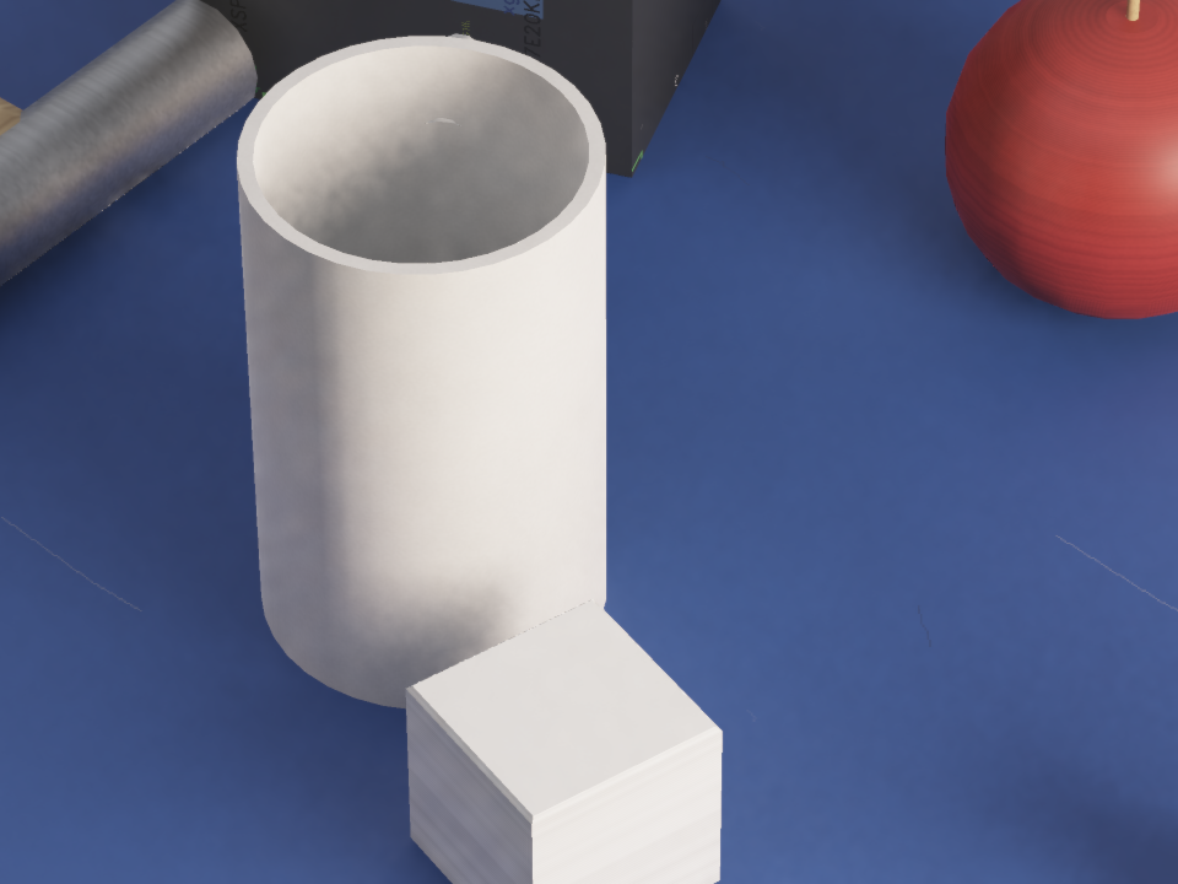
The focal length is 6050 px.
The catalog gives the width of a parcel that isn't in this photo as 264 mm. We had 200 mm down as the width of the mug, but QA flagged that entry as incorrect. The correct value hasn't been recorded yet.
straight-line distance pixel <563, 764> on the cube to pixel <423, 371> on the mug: 76 mm
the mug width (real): 67 mm
